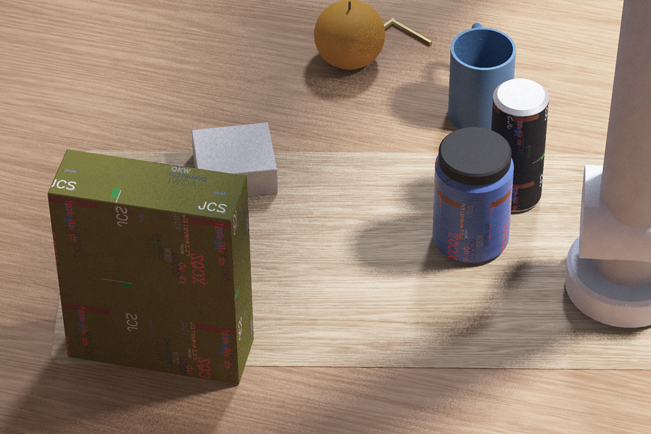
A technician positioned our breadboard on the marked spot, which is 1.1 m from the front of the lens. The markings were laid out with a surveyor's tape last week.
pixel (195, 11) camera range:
2.5 m
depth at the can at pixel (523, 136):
2.2 m
